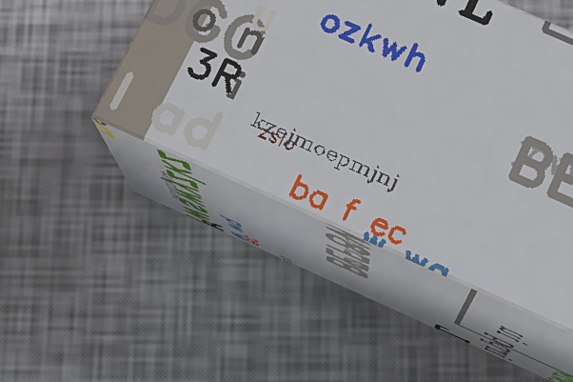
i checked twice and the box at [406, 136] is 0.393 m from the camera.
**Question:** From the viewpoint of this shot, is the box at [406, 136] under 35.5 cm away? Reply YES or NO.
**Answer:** NO.

